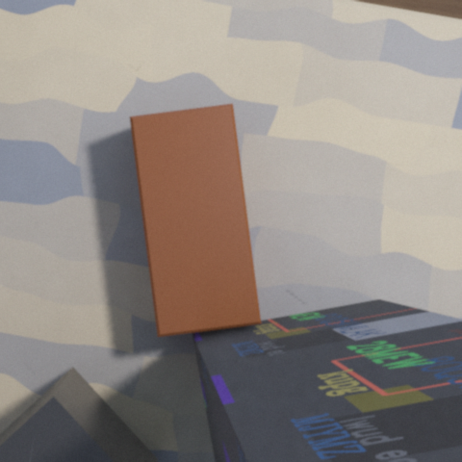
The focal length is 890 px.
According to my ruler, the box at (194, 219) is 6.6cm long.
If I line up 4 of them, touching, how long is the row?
26.4cm

